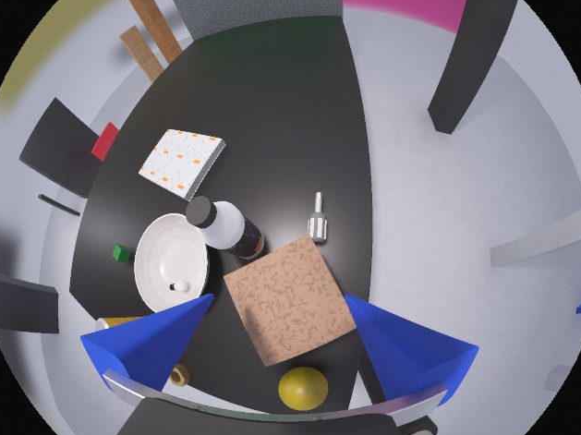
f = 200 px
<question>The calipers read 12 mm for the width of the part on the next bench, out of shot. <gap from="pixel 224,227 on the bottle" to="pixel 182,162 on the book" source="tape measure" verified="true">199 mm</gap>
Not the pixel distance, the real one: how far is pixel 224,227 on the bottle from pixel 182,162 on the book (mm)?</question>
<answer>199 mm</answer>
